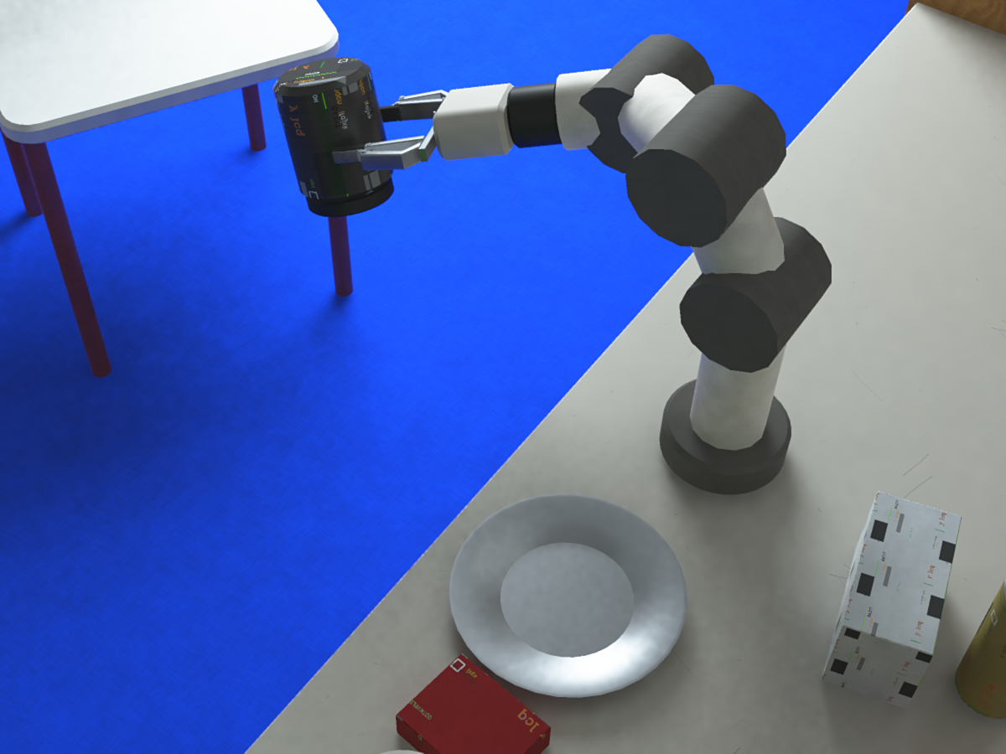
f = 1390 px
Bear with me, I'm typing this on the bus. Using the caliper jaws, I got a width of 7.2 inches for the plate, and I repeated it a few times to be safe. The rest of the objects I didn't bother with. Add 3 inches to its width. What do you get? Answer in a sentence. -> That comes to 10.2 inches.
